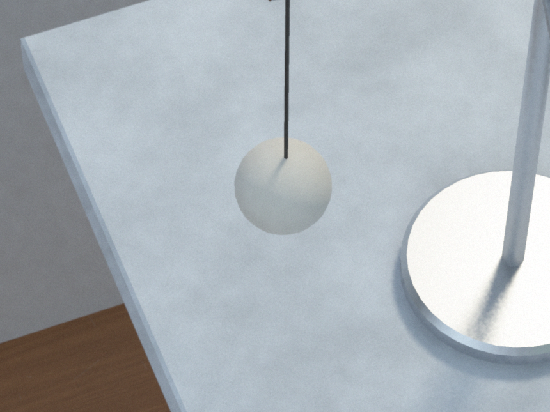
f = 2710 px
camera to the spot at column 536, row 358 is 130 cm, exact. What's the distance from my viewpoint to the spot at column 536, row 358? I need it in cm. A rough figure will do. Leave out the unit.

130

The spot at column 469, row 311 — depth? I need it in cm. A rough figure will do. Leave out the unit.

131

